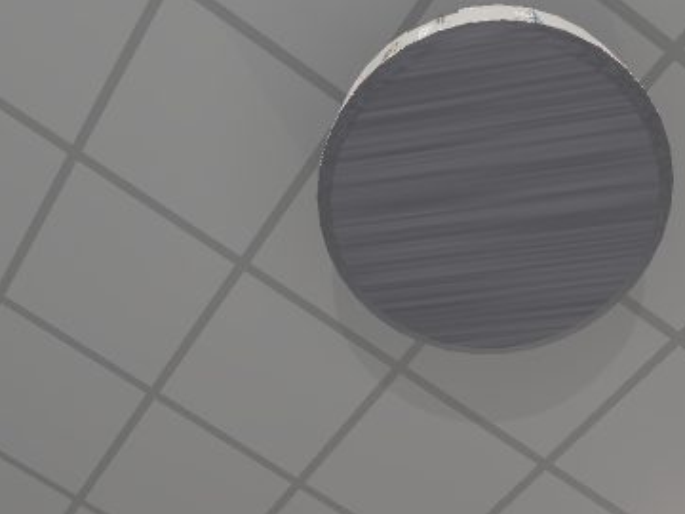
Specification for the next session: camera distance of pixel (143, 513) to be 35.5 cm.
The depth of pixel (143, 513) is 30.1 cm.
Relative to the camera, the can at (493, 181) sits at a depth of 20.3 cm.
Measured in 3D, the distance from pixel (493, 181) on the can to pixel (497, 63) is 2.7 cm.
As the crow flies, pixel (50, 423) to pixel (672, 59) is 22.5 cm.
